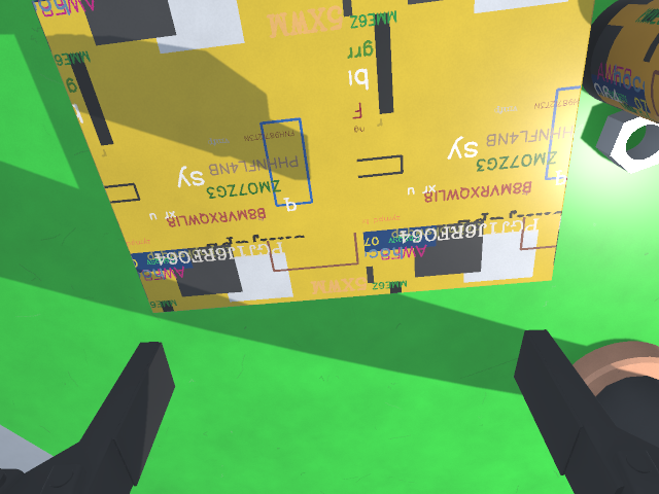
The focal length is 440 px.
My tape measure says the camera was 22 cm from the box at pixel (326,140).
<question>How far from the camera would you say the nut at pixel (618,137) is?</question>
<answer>27.1 cm.</answer>
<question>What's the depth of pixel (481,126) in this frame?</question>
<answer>21.5 cm.</answer>
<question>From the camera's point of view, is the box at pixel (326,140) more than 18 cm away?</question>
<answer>Yes.</answer>
